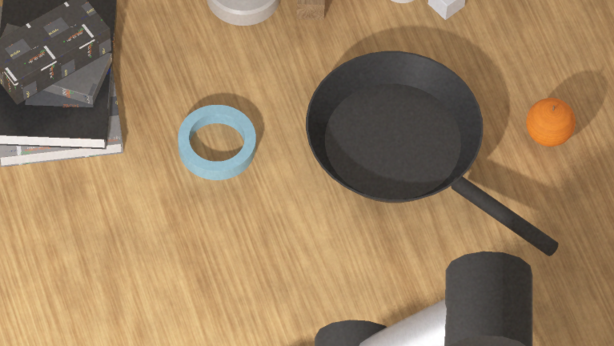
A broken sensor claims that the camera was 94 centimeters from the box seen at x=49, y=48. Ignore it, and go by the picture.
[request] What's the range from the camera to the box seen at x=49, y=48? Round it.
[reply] around 366 centimeters
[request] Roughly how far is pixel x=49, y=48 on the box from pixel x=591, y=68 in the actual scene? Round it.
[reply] around 76 centimeters
